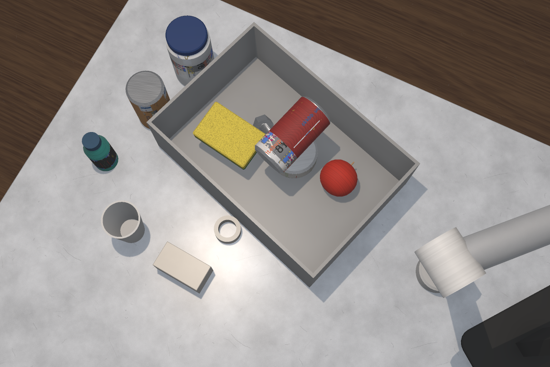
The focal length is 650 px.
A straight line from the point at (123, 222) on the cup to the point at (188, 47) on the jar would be 32.9 cm long.
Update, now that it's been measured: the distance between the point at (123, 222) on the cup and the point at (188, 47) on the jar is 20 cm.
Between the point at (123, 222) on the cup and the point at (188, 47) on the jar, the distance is 20 cm.
